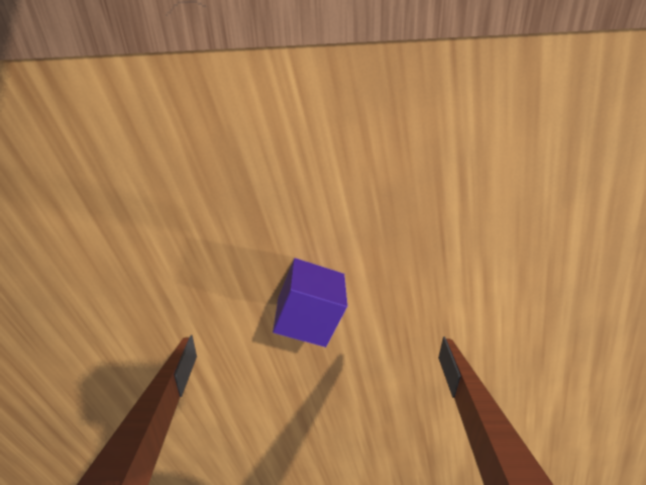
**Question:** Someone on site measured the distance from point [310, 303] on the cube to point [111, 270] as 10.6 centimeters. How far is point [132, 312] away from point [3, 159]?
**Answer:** approximately 9.3 centimeters

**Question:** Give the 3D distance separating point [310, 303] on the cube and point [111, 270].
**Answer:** 10.6 centimeters

